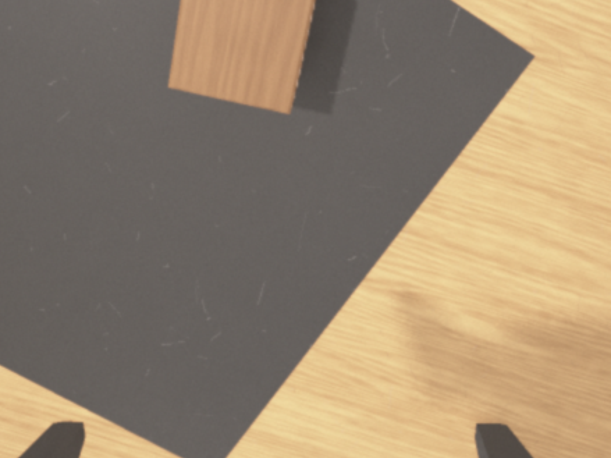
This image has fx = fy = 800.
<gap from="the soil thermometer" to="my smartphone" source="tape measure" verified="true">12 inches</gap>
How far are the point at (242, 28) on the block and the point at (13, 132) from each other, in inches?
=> My estimate is 7 inches.
